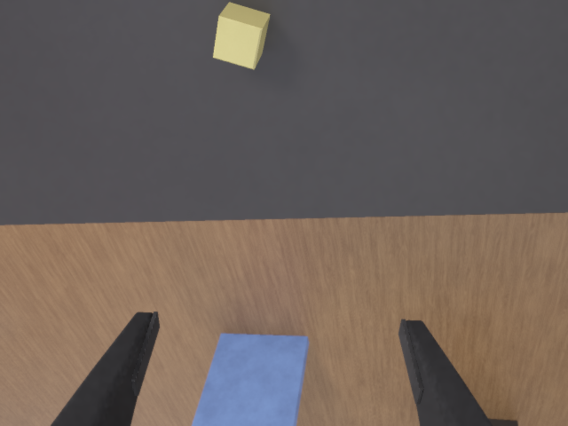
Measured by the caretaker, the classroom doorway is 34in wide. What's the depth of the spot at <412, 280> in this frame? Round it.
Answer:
67in
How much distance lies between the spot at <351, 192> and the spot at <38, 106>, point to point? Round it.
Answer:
9in
